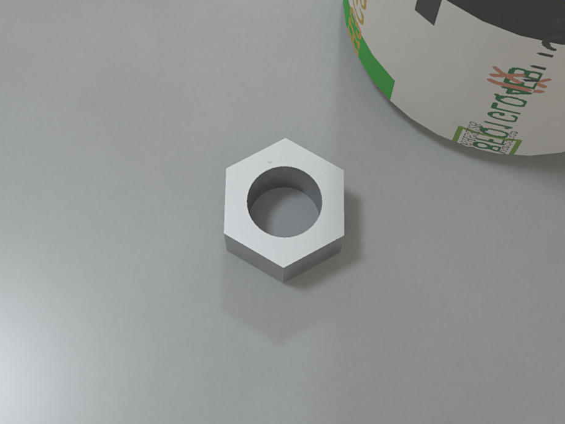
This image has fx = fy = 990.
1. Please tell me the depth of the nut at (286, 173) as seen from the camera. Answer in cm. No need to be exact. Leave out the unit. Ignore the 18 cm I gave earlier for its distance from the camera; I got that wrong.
22
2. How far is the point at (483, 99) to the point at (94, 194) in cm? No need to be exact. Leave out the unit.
9
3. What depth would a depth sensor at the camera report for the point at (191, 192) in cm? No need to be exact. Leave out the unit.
23
